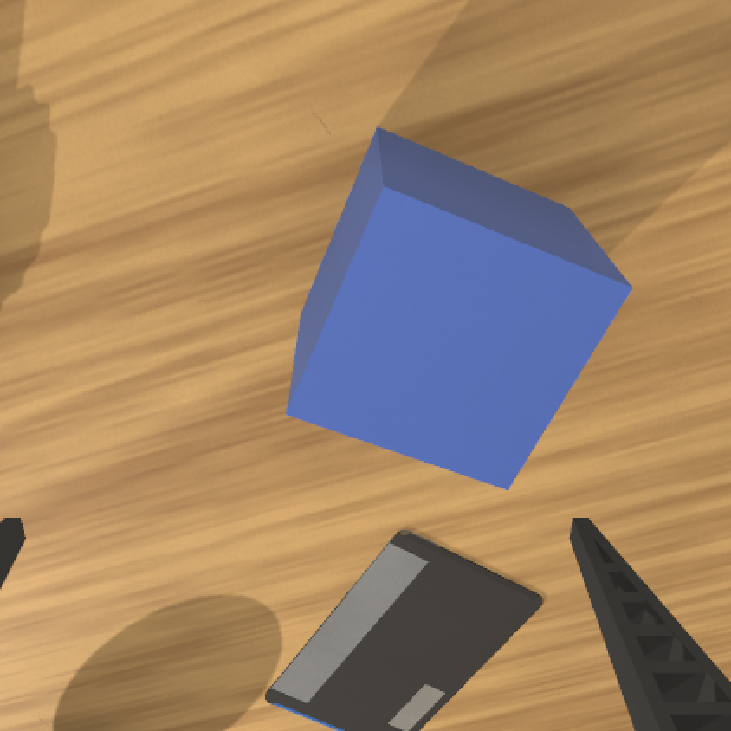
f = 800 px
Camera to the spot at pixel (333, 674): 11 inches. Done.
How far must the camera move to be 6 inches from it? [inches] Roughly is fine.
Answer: 5 inches.
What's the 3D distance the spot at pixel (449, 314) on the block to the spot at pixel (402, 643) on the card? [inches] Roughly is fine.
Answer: 6 inches.
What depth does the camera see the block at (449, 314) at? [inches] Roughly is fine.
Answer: 6 inches.
